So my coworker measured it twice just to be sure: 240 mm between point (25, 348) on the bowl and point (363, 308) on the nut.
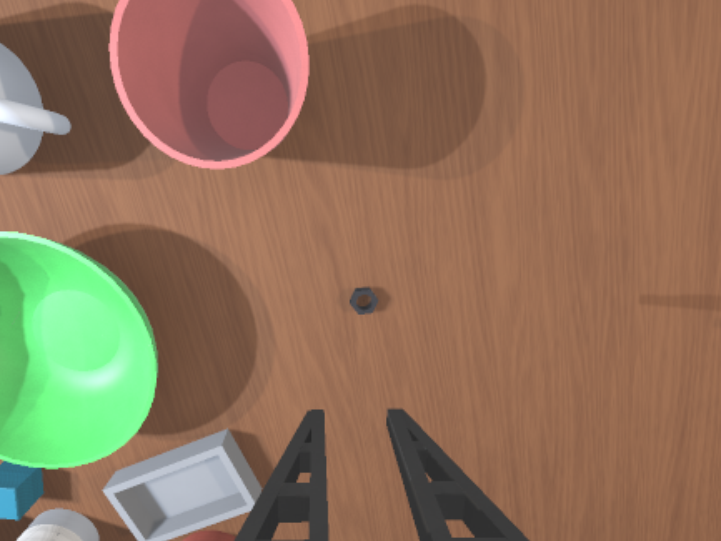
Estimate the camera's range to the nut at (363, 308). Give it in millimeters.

267 mm

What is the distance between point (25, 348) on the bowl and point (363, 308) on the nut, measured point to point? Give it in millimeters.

240 mm

